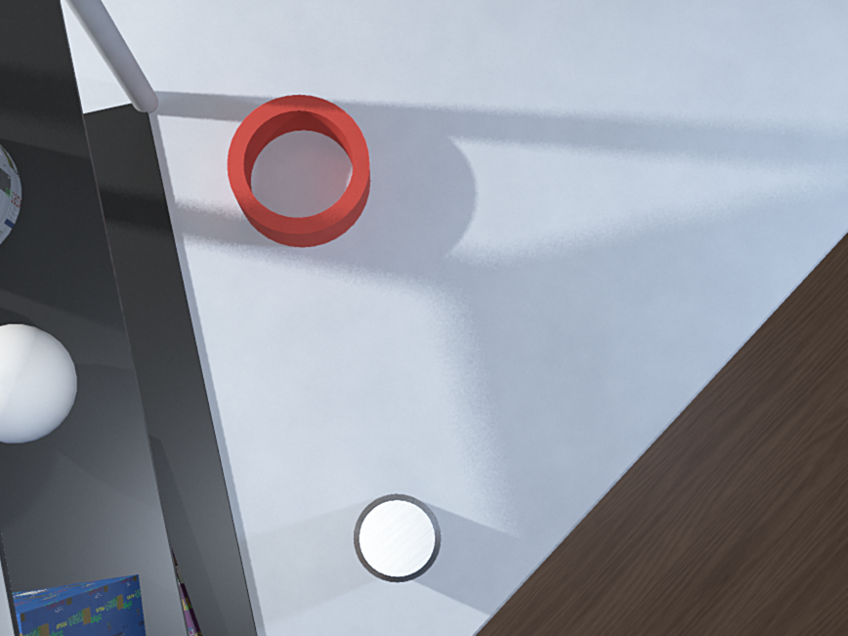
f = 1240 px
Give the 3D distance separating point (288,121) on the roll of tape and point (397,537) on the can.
31.9cm
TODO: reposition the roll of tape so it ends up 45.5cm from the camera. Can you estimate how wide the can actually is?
5.2cm
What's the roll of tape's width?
9.8cm
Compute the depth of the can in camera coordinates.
74.5cm
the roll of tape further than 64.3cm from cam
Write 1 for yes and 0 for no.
1
